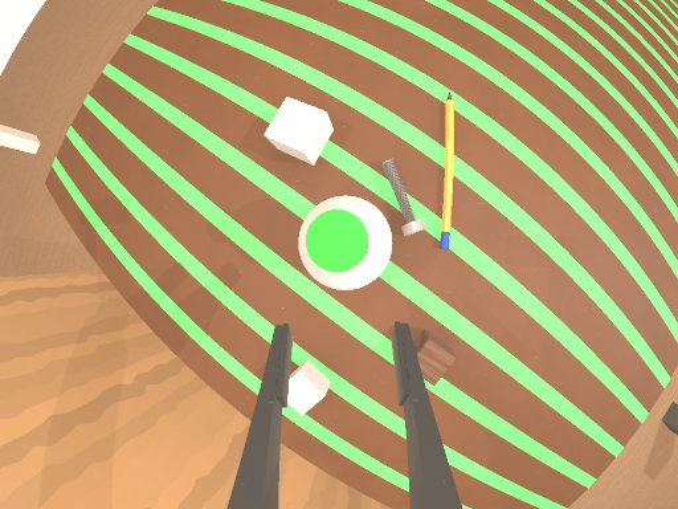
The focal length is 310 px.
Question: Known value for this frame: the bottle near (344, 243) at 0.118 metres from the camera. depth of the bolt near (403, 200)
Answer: That's 0.197 metres.

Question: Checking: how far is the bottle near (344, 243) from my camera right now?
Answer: 0.118 metres.

